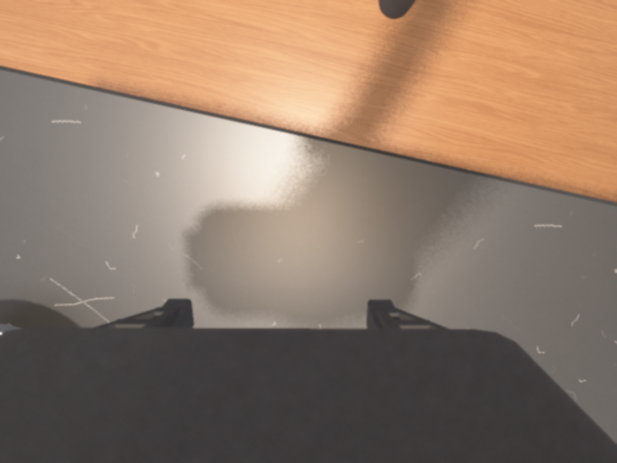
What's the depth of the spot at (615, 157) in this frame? 100.2 cm.
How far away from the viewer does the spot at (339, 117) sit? 97.6 cm.
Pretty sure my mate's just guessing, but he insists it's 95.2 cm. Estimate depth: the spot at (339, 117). 97.6 cm.
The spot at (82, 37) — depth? 92.5 cm.
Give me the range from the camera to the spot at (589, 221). 17.3 cm.
